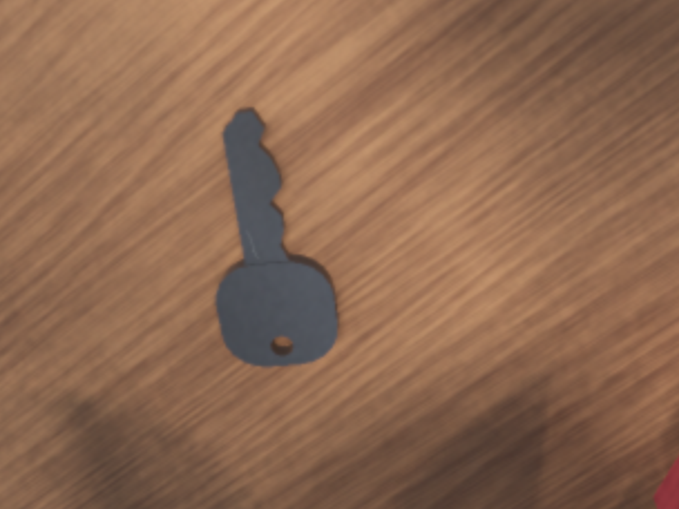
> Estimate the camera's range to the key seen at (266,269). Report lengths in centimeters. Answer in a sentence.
Seen from the camera, the key seen at (266,269) lies at a depth of 17.7 cm.
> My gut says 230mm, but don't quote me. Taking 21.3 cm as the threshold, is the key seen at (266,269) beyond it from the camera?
Nope.
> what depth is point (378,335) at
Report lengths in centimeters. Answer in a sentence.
Measured from the camera, point (378,335) is 18.6 cm away.
